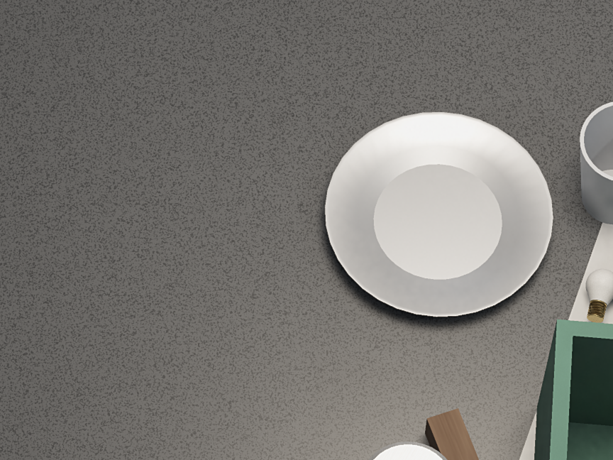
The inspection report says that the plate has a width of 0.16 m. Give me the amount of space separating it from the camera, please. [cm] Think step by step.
True size ≈ 16.0 cm (as stated)
Edge pixels: (326, 214), (552, 214)
Size in the image = 552 − 326 = 226 px
Focal length ≈ 2820 px
Distance = focal length × true size ÷ size in the image = 2820 × 16.0 ÷ 226 = 199.6 cm
